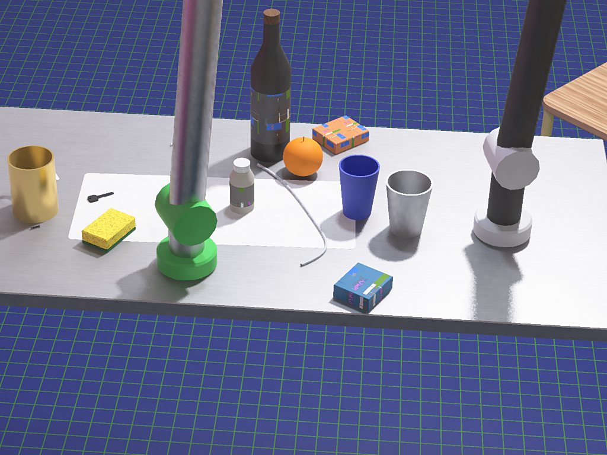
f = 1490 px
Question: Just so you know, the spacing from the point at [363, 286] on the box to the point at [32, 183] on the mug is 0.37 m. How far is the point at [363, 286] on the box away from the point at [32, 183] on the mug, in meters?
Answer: It comes to 0.37 m.

